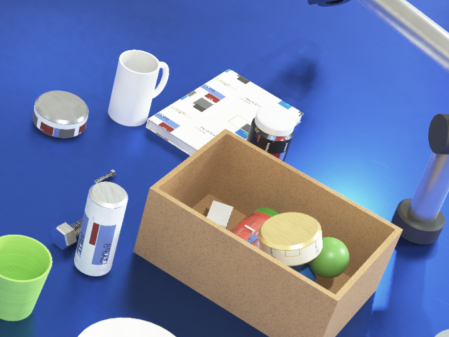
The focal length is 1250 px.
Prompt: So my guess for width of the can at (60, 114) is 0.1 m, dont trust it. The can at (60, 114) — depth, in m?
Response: 1.92

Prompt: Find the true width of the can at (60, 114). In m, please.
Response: 0.08

